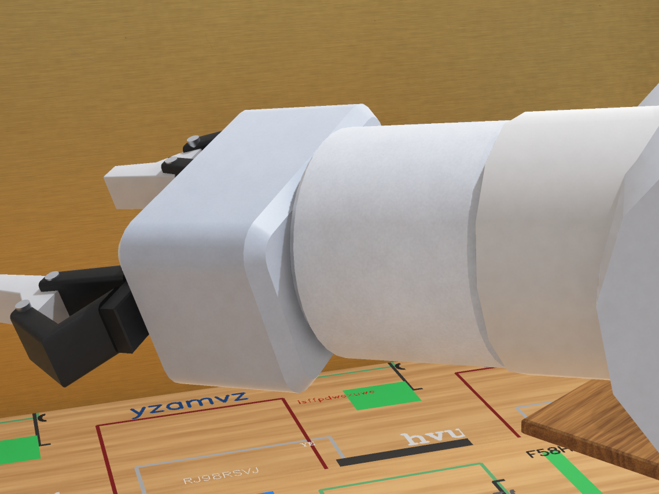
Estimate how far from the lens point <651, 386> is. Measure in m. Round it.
About 0.27 metres from the camera.
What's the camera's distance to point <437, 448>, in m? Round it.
I'd say 0.78 metres.
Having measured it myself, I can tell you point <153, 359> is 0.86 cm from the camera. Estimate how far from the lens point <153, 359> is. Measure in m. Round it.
I think there's been a mix-up: it looks like 0.86 metres, not 0.86 cm.
